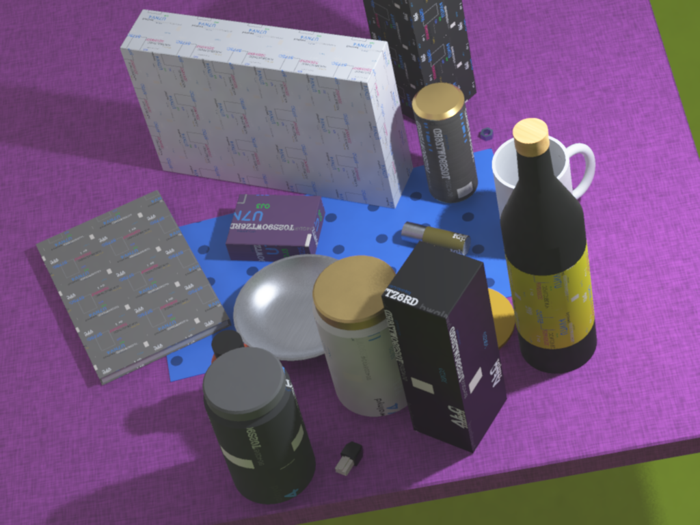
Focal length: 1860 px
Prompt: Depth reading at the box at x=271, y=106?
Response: 191 centimetres.

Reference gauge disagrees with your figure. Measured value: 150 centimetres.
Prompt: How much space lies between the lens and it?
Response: 150 centimetres.

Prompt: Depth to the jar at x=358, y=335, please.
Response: 133 centimetres.

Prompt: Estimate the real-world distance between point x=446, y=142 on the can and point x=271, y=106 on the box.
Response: 14 centimetres.

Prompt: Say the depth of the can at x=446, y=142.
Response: 148 centimetres.

